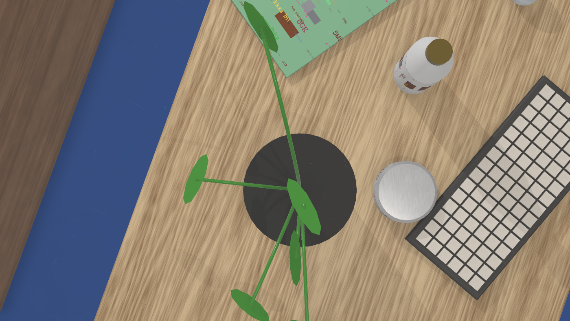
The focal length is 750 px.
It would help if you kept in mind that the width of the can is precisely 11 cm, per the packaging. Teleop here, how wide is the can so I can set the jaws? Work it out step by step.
Physical size = 11.0 cm (given)
So the width is 11.0 cm.
